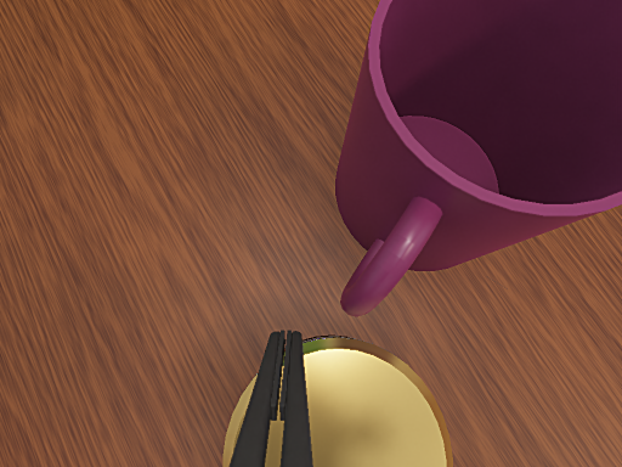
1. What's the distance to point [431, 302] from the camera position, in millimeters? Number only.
175
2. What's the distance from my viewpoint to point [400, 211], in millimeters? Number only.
118
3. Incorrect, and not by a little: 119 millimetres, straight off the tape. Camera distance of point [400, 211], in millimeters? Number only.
119
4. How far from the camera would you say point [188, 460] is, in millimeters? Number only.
156
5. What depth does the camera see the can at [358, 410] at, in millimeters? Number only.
131
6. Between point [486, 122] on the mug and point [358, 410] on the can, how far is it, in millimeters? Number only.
150
